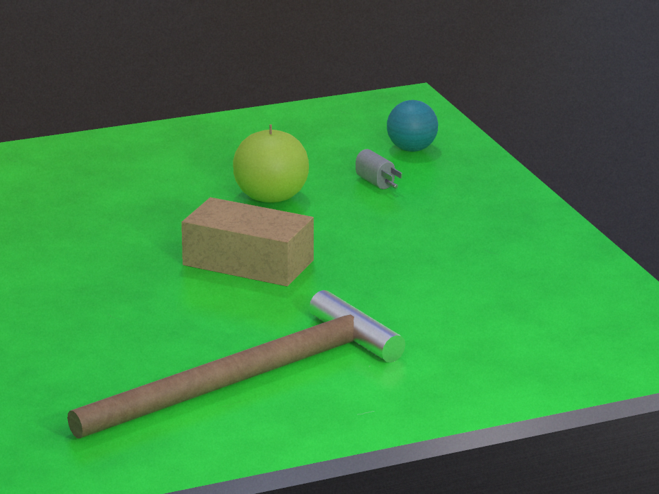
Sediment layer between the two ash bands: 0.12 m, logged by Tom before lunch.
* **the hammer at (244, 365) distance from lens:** 1.9 m.
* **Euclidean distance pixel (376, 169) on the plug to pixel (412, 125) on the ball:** 0.1 m.
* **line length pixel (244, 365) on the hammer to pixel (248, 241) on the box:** 0.2 m.
